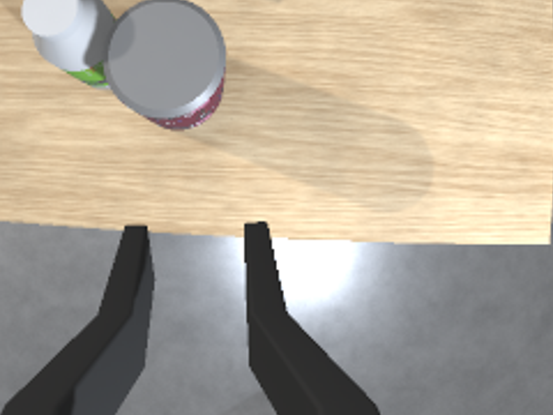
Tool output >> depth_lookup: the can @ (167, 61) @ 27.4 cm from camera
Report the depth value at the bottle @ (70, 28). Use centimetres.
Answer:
About 25.2 cm.
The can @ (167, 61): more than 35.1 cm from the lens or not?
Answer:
No.
